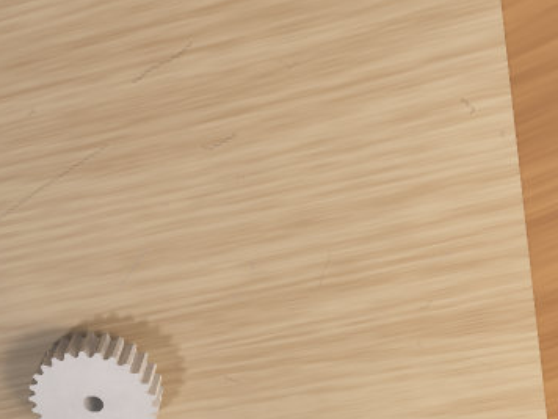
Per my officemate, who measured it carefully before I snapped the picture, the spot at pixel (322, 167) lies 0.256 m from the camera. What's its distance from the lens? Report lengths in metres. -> 0.256
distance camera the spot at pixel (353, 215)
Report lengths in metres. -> 0.263
